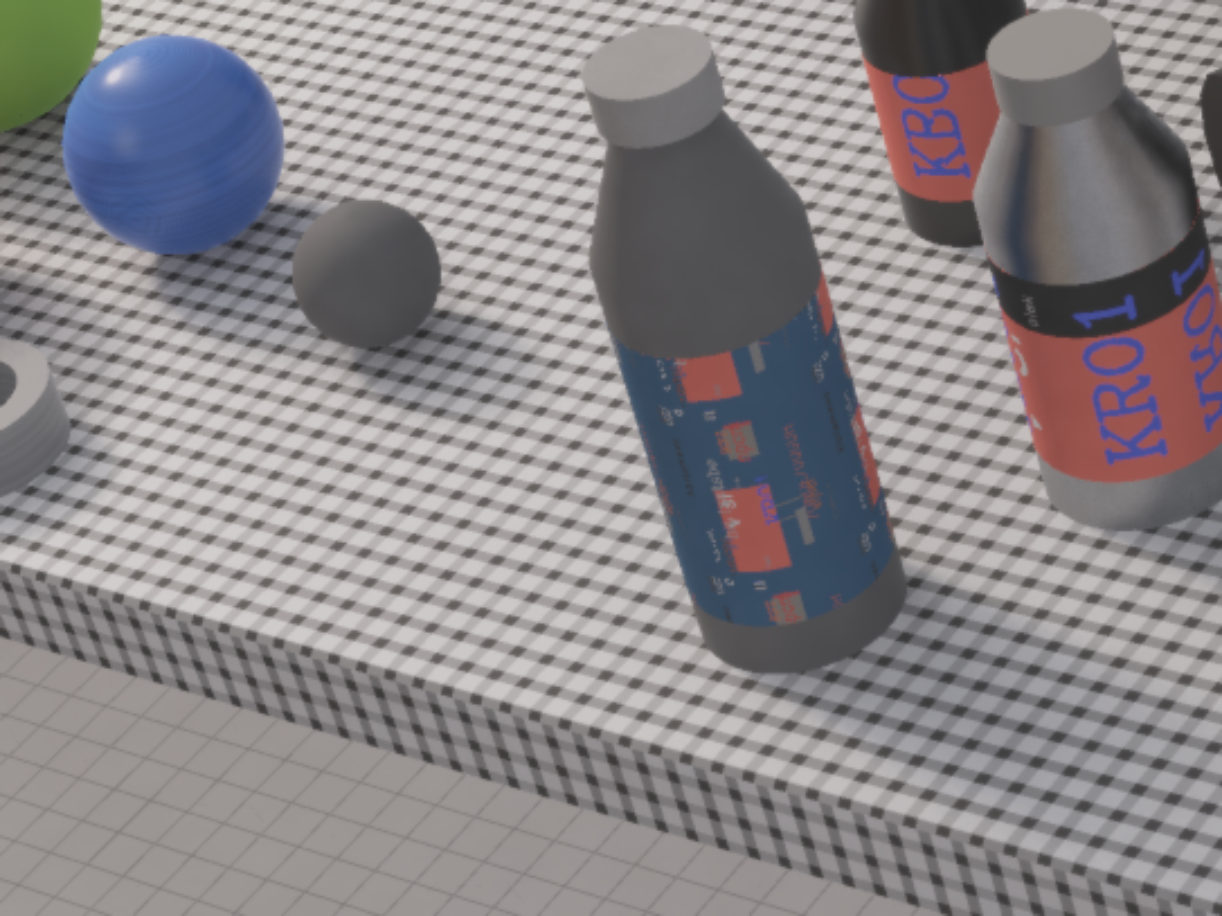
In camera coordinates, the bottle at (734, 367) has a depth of 109.5 cm.
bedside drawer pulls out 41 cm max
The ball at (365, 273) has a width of 3.9 cm.
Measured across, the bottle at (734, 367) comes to 5.1 cm.
